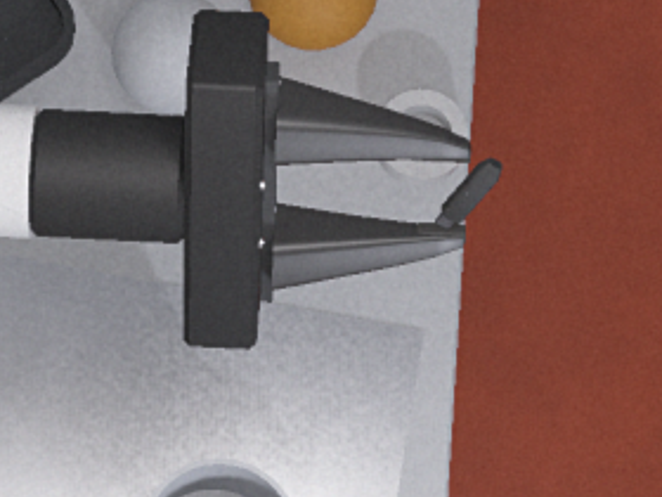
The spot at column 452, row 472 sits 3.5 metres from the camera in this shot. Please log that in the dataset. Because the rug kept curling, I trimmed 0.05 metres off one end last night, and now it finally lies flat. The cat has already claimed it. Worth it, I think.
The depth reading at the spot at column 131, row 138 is 2.3 metres.
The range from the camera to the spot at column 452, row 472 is 3.5 metres.
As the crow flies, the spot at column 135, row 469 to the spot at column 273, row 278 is 0.4 metres.
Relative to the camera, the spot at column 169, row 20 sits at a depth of 2.7 metres.
